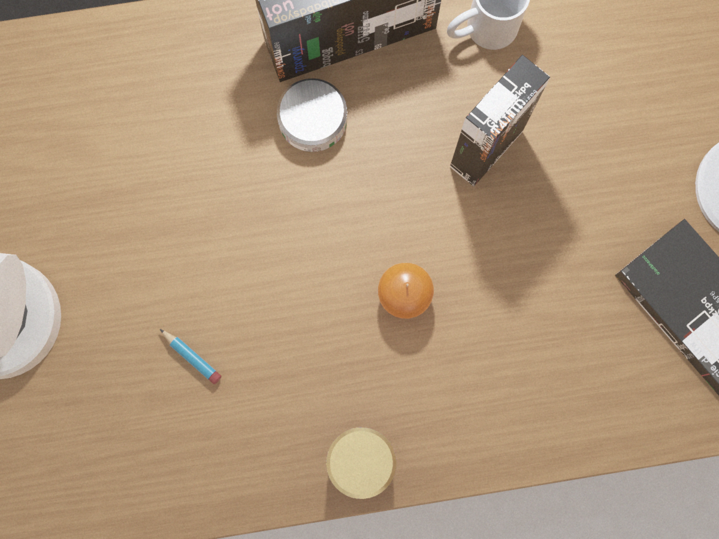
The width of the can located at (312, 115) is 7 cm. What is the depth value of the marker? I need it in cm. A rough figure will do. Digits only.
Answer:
96
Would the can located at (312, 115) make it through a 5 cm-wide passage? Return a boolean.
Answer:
false
